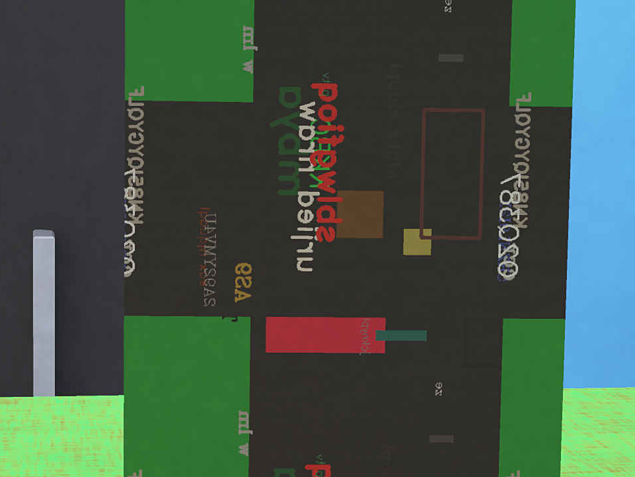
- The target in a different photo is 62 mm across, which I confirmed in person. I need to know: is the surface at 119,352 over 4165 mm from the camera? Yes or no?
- No.
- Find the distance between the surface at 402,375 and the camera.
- 363 mm.
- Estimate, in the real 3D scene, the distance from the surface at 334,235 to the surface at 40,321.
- 3208 mm.
